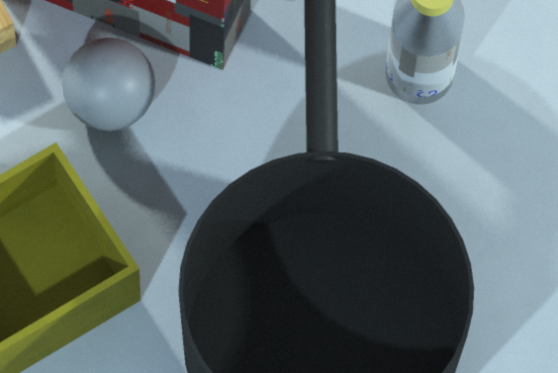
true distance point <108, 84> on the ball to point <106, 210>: 0.1 m
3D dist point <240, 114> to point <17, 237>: 0.19 m
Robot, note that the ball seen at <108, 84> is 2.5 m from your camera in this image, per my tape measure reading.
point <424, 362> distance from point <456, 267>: 0.09 m
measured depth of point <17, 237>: 2.52 m
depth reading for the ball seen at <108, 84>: 2.5 m
